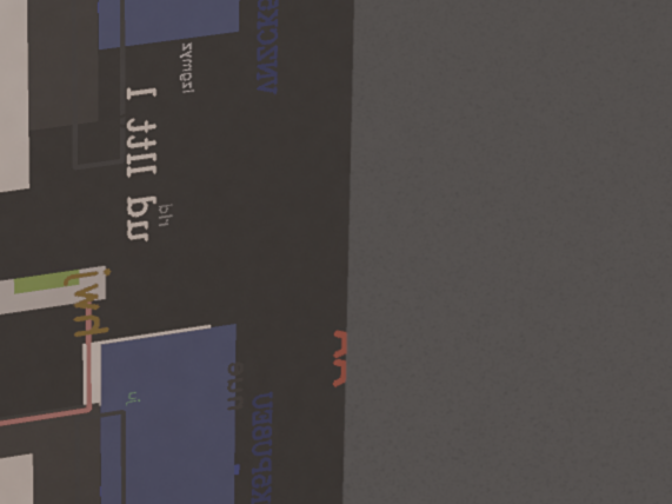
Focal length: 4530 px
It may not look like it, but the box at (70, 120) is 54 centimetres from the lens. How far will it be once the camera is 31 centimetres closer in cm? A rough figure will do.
23 centimetres

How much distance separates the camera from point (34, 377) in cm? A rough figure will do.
55 centimetres

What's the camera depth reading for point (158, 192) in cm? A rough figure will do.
55 centimetres

